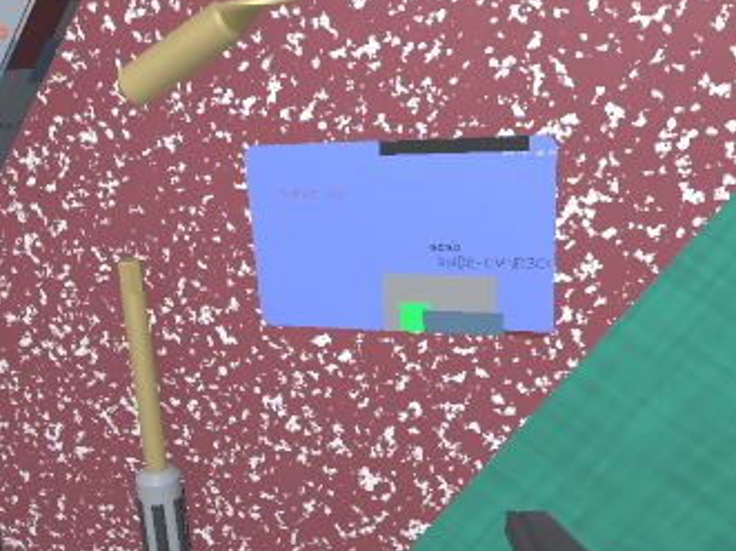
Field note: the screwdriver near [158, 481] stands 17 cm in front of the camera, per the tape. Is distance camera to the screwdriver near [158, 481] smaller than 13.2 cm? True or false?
false
